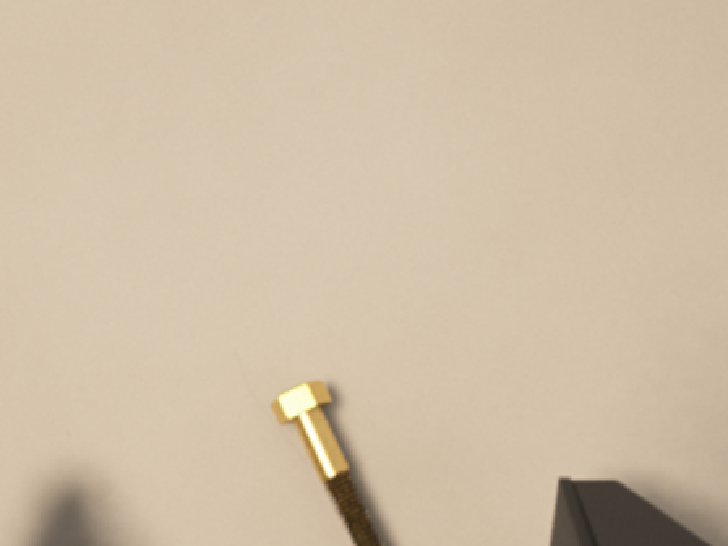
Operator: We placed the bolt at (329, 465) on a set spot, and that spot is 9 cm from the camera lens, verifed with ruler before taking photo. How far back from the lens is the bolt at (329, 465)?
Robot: 9 cm
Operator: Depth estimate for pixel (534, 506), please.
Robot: Approx. 9.1 cm
